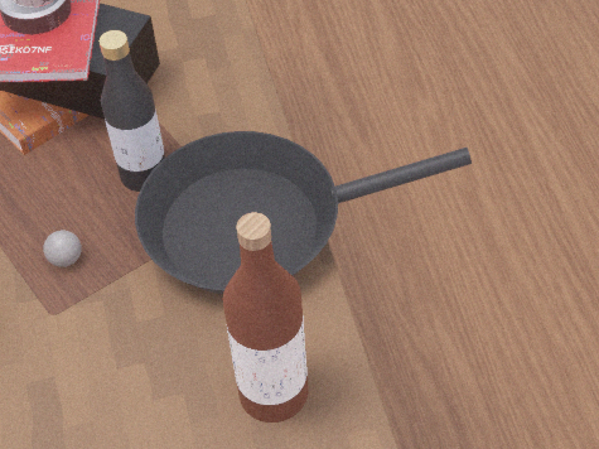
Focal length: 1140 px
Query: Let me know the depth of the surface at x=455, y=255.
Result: Roughly 2304 millimeters.
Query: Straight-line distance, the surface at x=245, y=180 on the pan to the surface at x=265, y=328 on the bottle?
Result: Roughly 382 millimeters.
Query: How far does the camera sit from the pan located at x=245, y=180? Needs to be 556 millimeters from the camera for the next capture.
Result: Roughly 1441 millimeters.
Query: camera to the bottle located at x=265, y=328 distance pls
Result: Roughly 1093 millimeters.
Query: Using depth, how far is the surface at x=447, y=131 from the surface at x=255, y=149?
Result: Roughly 1136 millimeters.
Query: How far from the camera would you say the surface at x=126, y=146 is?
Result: Roughly 1375 millimeters.
